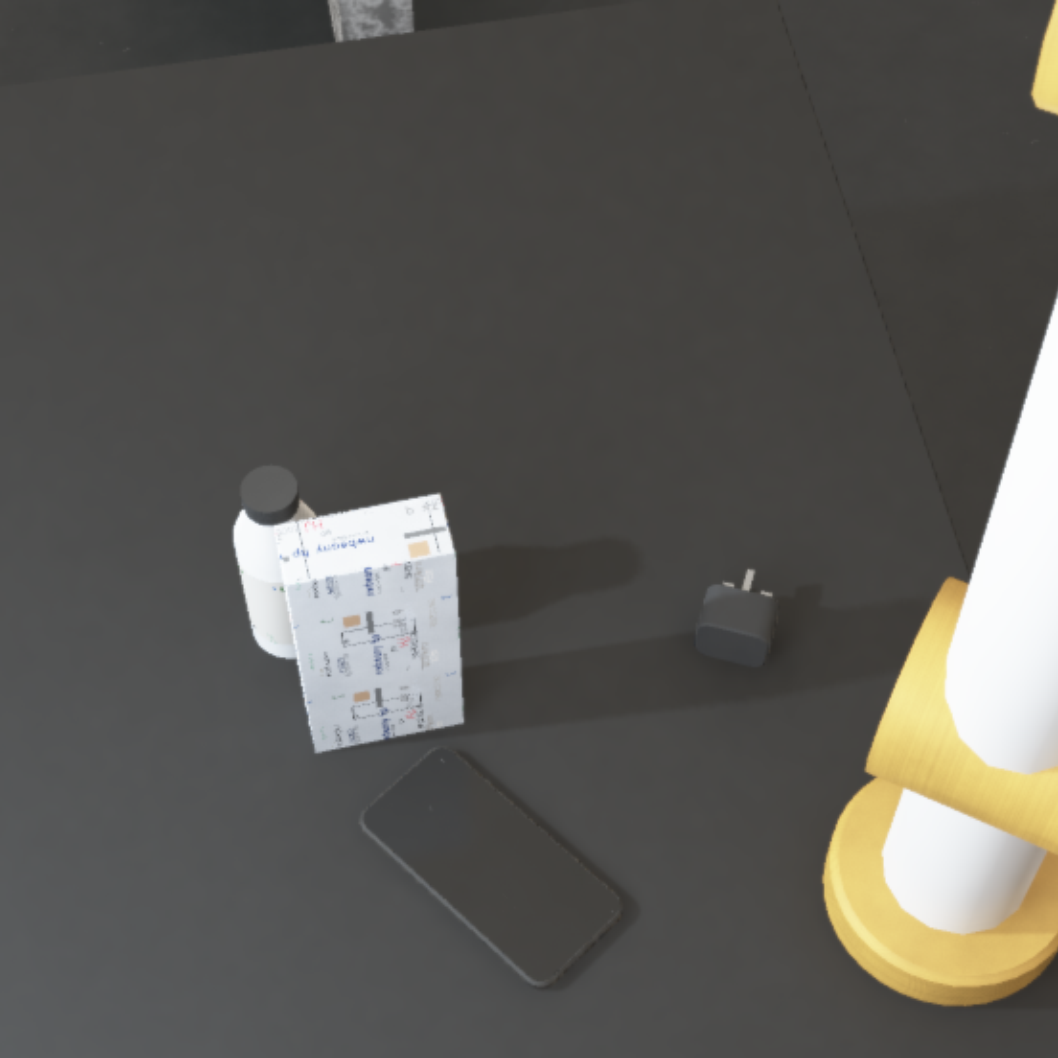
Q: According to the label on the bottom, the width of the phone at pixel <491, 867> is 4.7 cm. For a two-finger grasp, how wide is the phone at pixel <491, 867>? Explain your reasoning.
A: True span ≈ 4.7 cm (from the question)
So the width is 4.7 cm.
